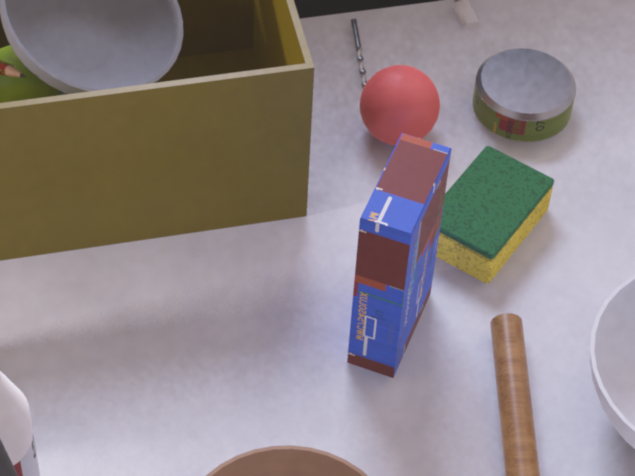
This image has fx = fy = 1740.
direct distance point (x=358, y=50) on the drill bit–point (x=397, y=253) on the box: 0.37 metres
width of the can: 0.08 metres
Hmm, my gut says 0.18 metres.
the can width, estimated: 0.08 metres
